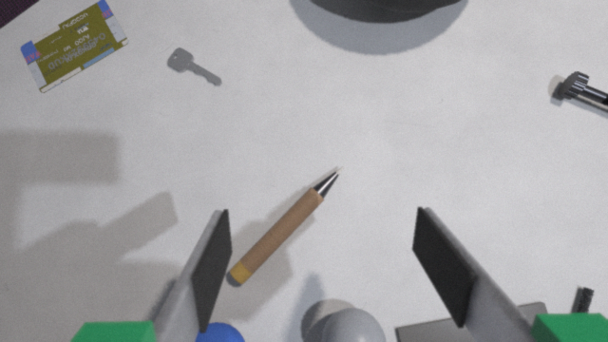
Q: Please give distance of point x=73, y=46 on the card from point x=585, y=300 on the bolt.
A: Straight line: 43.8 cm.
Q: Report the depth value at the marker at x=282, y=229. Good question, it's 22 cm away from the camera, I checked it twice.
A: 22 cm.
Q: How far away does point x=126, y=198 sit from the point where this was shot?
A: That's 24.7 cm.
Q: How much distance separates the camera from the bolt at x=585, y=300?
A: The camera is 20.6 cm from the bolt at x=585, y=300.
